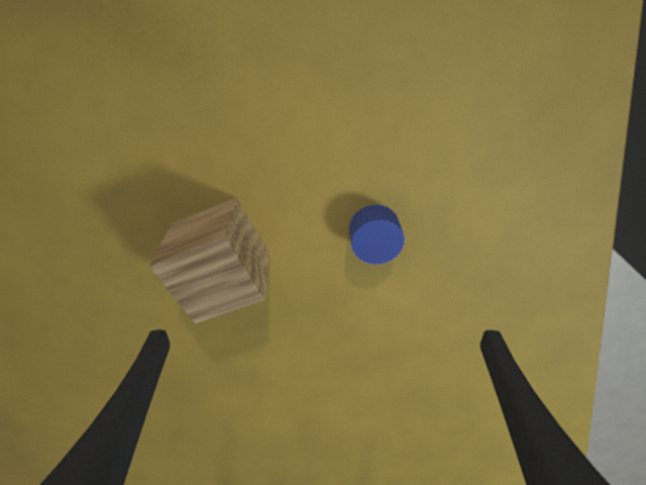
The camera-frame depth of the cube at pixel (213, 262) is 213 millimeters.
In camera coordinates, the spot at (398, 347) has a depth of 310 millimeters.
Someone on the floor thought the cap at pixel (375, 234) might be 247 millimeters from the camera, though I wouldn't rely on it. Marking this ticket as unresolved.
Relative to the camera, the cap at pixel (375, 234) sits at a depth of 236 millimeters.
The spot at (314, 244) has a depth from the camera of 260 millimeters.
